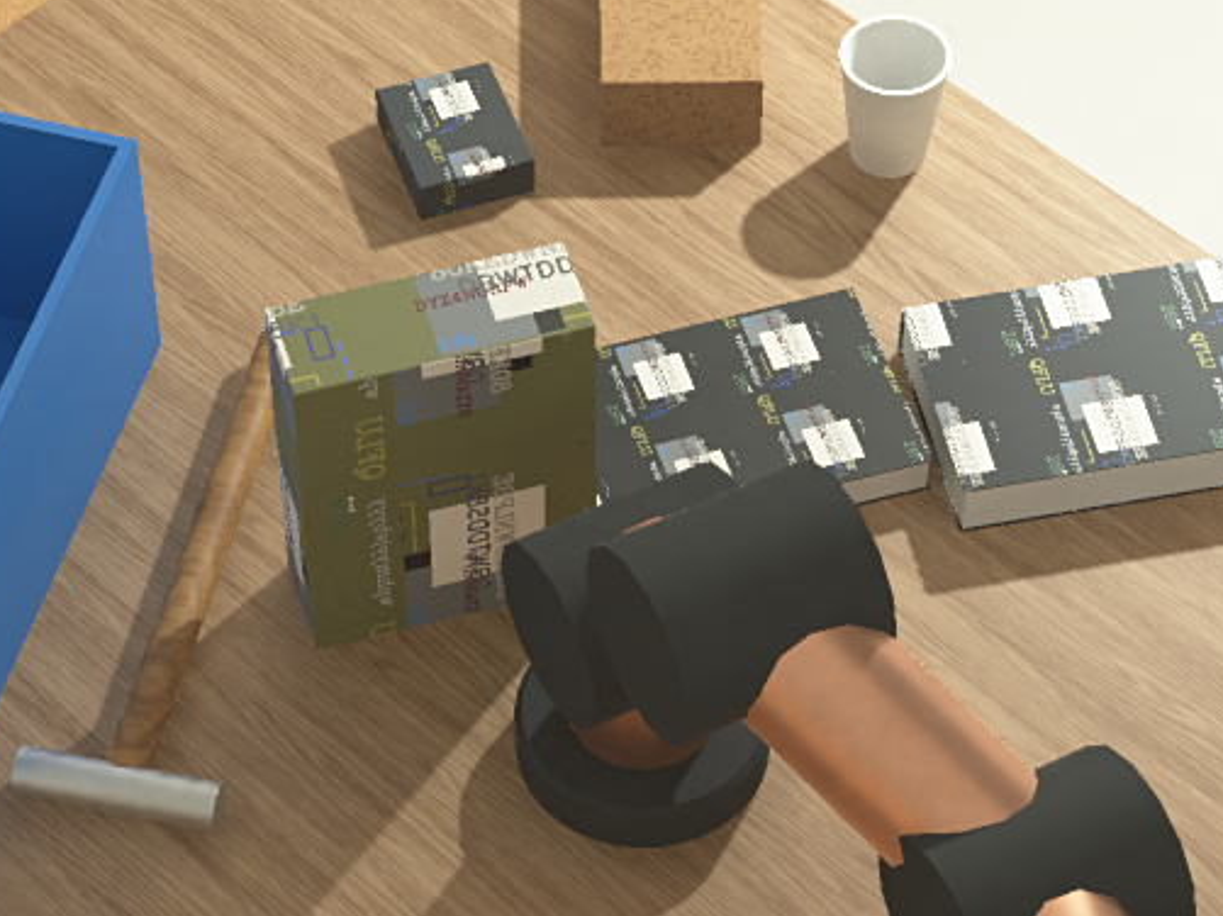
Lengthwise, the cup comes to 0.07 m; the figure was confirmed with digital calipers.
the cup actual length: 0.07 m.
